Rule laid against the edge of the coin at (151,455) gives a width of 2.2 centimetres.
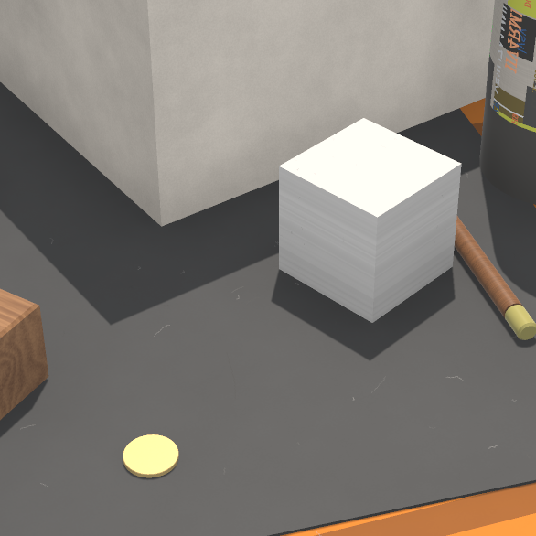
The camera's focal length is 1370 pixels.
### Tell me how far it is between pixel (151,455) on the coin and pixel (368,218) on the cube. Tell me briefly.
Straight line: 13.5 centimetres.

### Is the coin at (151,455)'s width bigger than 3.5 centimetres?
no

